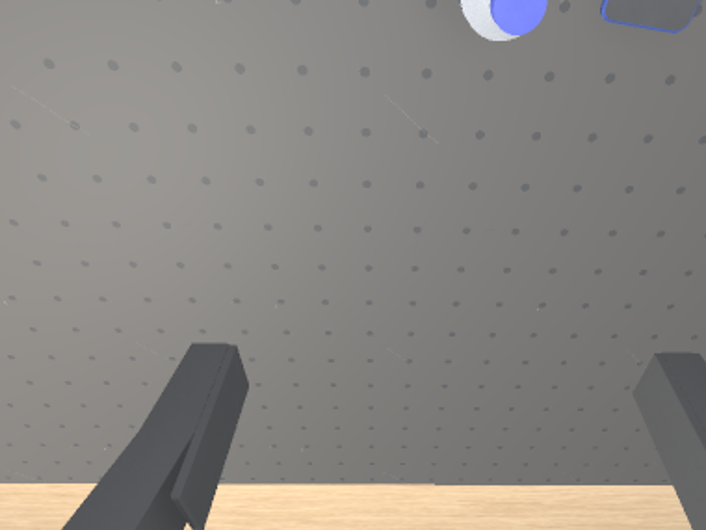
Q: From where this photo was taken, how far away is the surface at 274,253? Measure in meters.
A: 0.557 m
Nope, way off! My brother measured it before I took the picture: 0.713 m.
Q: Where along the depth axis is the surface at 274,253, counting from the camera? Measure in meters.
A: 0.713 m
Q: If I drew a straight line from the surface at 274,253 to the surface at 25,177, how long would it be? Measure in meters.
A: 0.332 m
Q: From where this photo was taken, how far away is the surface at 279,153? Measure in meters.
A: 0.614 m
